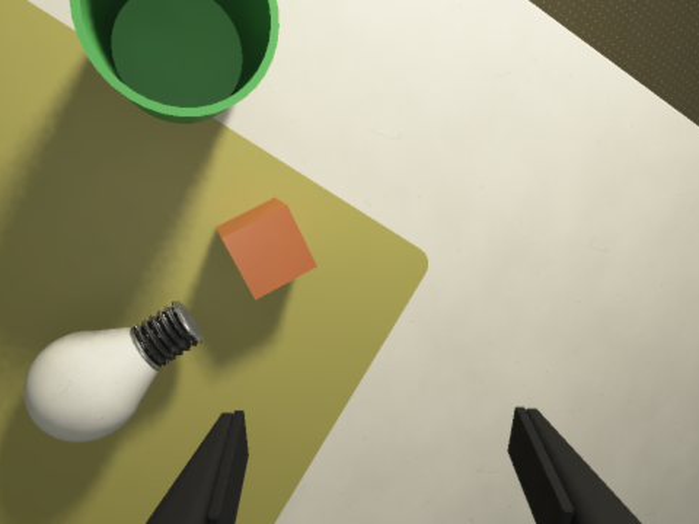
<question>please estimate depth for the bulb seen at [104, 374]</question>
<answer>approximately 236 mm</answer>
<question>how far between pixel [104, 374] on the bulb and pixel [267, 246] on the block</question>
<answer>approximately 95 mm</answer>
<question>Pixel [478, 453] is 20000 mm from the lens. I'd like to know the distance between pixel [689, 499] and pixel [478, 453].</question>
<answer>approximately 238 mm</answer>
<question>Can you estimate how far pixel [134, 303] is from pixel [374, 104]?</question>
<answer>approximately 172 mm</answer>
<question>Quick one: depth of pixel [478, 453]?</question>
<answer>About 375 mm, going by the photo. Is 20000 mm a typo?</answer>
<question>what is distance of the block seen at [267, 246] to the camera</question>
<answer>approximately 257 mm</answer>
